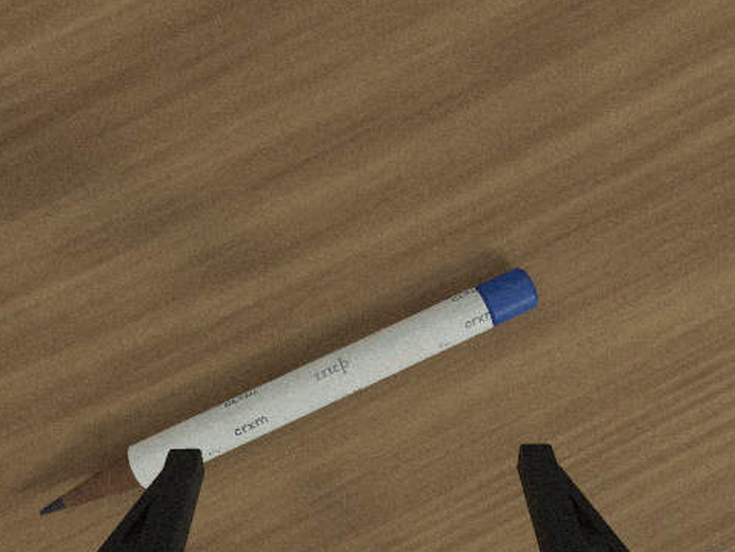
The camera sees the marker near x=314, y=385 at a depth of 17 centimetres.
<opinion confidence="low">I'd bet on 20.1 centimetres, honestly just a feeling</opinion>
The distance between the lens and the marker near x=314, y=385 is 17 centimetres.
